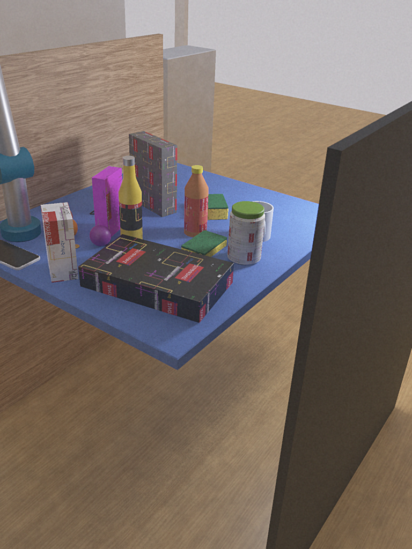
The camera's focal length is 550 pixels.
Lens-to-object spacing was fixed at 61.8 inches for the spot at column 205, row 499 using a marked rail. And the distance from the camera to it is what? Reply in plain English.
Measured from the camera, the spot at column 205, row 499 is 61.8 inches away.

